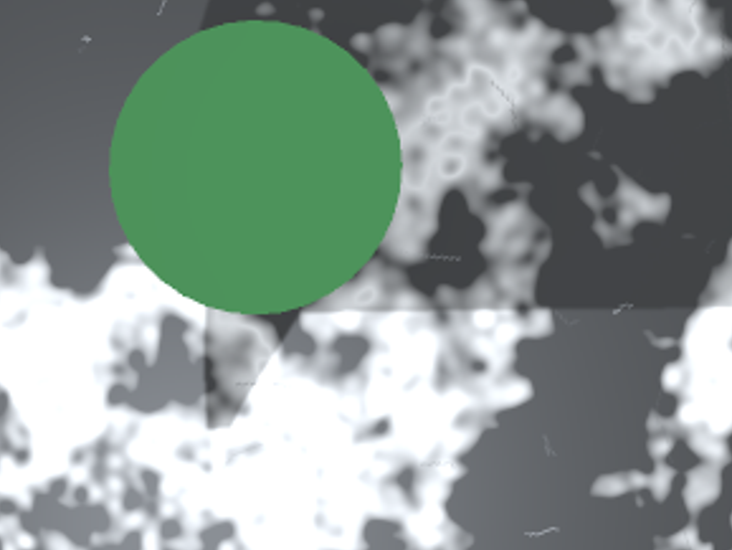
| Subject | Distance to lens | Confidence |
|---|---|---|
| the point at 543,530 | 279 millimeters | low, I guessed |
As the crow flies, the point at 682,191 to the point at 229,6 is 90 millimeters.
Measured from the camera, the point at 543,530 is 206 millimeters away.
